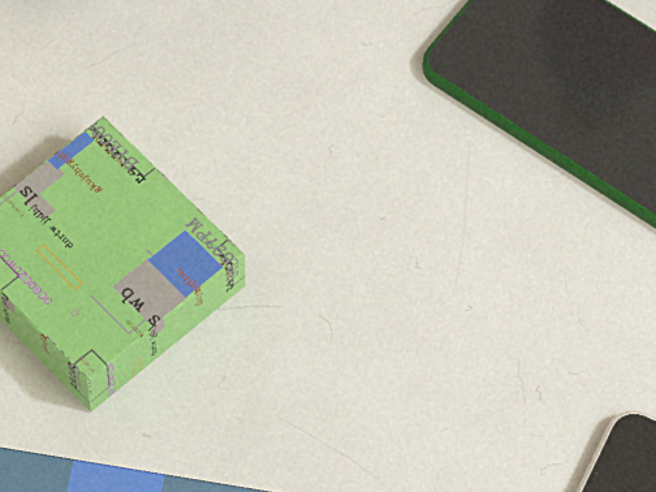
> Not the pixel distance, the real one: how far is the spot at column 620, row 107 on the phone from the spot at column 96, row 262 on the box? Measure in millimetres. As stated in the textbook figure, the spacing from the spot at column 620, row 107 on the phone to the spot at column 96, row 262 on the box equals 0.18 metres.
180 mm
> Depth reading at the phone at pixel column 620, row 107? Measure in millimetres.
1029 mm
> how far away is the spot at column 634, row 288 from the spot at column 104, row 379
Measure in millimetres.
172 mm
